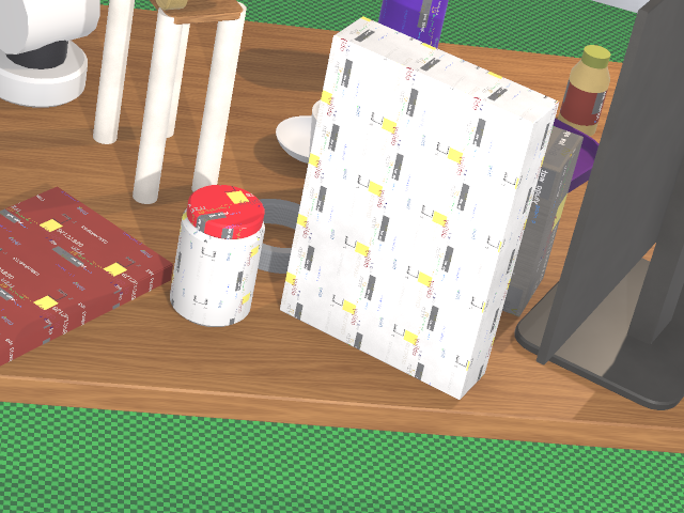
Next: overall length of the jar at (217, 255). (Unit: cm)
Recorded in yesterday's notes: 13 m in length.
13 m can't be right. It looks like about 13 cm.
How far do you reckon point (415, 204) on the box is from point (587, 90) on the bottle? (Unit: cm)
about 53 cm
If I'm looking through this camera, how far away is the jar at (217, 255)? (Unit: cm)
about 177 cm
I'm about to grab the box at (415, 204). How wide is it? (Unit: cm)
about 20 cm
